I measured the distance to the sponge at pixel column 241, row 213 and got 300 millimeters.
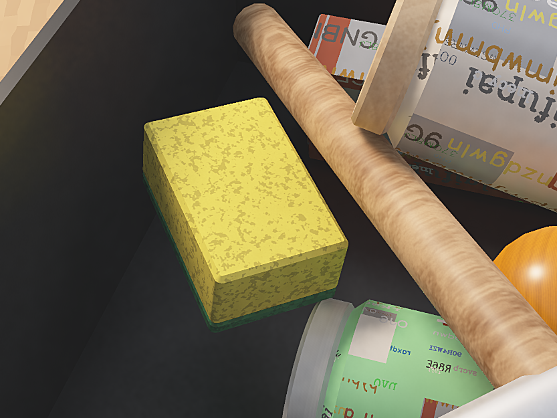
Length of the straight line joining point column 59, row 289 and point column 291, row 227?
85 millimeters
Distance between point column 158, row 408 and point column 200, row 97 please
144 millimeters
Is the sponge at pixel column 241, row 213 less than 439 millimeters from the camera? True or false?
True
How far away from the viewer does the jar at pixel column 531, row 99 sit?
267 millimeters
